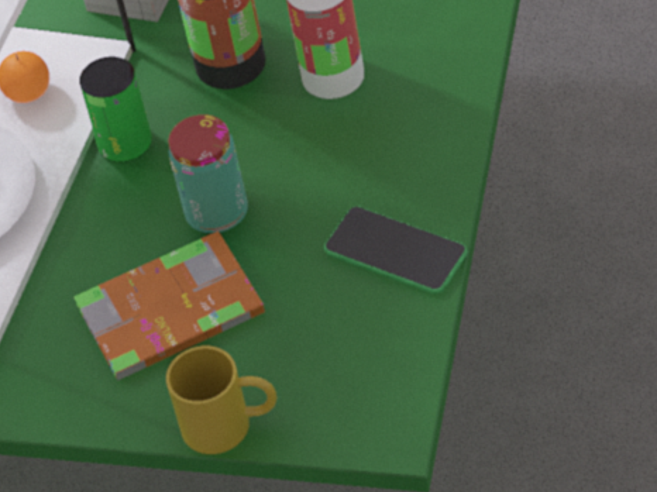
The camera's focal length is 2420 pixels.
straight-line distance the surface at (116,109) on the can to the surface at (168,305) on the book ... 0.25m
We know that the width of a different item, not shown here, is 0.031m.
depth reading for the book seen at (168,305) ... 2.71m
